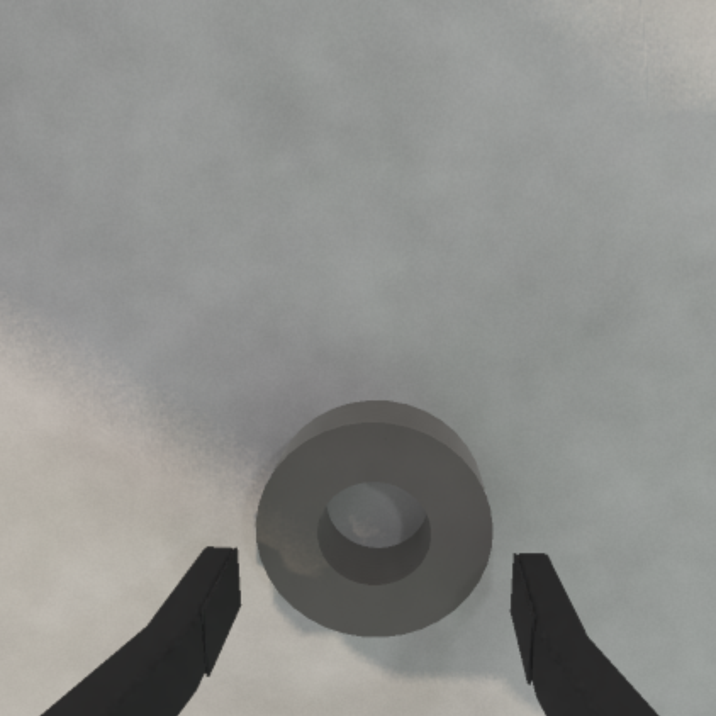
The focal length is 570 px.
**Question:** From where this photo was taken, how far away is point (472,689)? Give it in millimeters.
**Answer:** Around 194 mm.

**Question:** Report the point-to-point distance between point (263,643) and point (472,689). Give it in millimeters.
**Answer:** Around 72 mm.

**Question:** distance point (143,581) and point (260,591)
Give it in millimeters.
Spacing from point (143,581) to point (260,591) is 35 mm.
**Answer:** 35 mm.

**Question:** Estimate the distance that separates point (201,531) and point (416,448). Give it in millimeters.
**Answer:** Around 73 mm.

